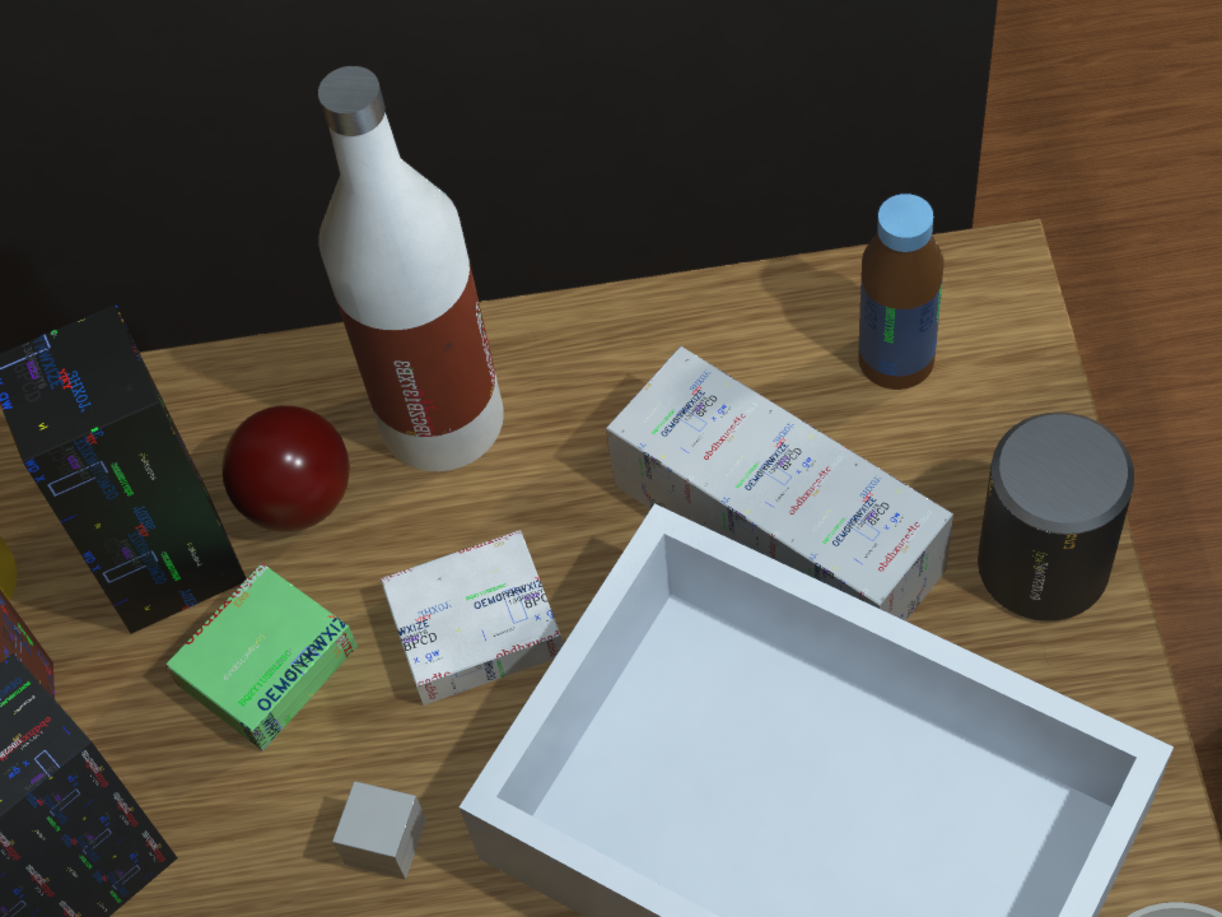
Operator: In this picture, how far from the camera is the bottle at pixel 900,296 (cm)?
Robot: 117.1 cm
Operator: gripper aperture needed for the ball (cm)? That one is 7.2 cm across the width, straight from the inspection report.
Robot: 7.2 cm
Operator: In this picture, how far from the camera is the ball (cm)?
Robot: 117.6 cm
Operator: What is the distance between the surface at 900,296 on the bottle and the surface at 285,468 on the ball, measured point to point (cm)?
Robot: 35.9 cm
